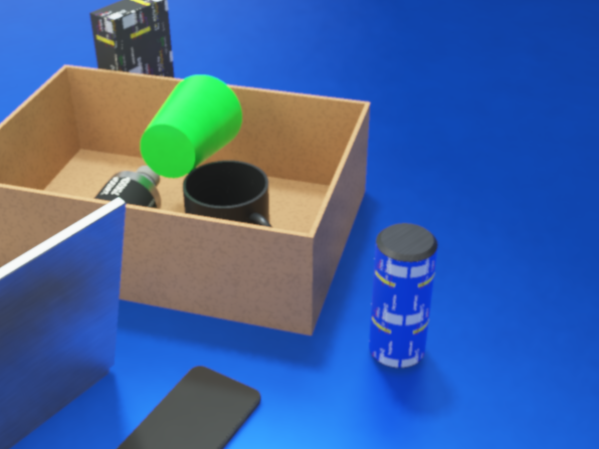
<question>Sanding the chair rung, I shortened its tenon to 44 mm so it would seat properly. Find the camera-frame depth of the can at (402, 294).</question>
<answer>746 mm</answer>
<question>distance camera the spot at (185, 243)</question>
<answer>811 mm</answer>
